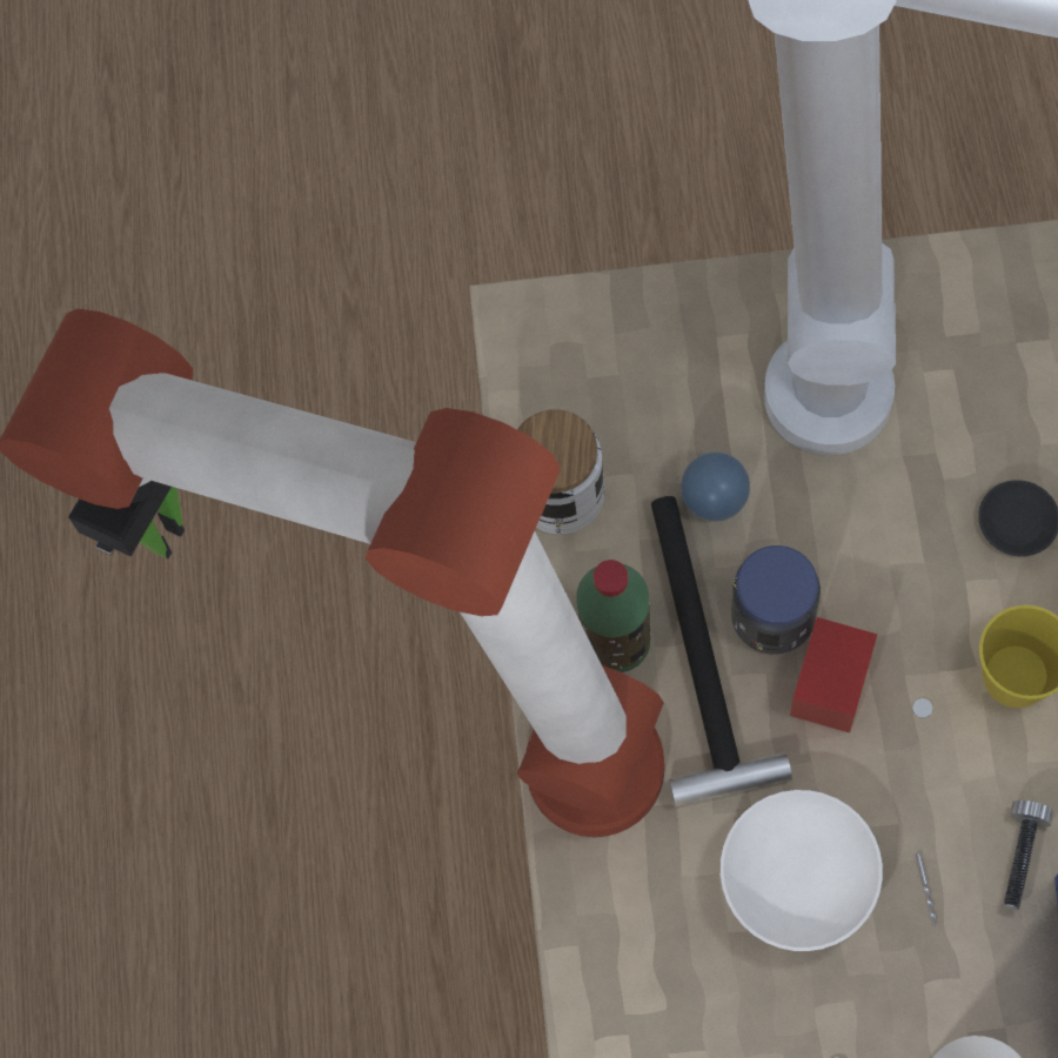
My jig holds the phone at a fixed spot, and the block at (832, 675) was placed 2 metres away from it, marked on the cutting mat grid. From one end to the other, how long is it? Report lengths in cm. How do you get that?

Depth = 200.0 cm (as stated)
Endpoints: (819, 723), (847, 625)
Span in the image = sqrt((847 - 819)^2 + (723 - 625)^2) = 102 px
Focal length: about 2130 px
Physical span = depth * span in the image / focal length = 200.0 * 102 / 2130 = 9.6 cm
